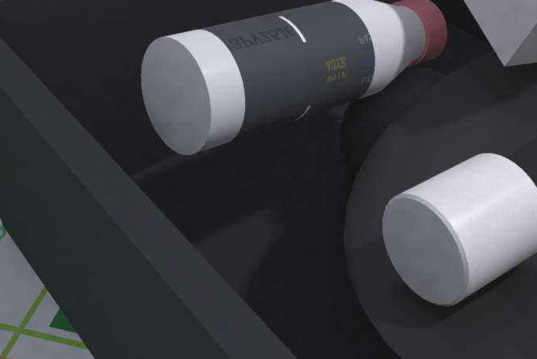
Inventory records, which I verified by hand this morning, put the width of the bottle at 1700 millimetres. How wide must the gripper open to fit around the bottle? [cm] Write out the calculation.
1700 millimetres can't be right, so I'll go by the picture.
Depth ≈ 31.8 cm
Endpoints: (278, 12), (311, 114)
Apparent span = √((311 - 278)² + (114 - 12)²) = 107 px
Focal length ≈ 820 px
Actual span = depth × apparent span / focal length = 31.8 × 107 / 820 = 4.1 cm
